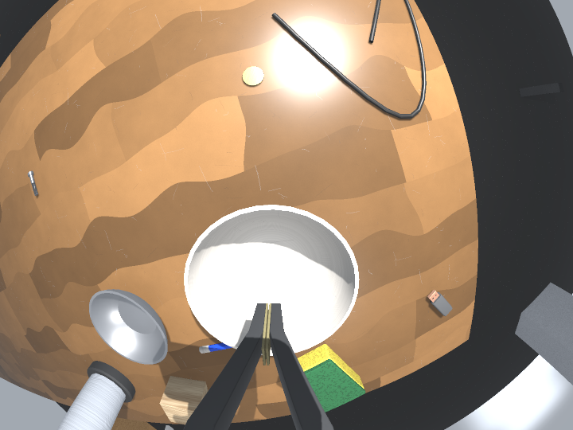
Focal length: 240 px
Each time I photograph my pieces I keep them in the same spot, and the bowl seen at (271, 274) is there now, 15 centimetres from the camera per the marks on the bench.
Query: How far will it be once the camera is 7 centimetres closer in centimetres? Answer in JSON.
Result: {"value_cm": 8}
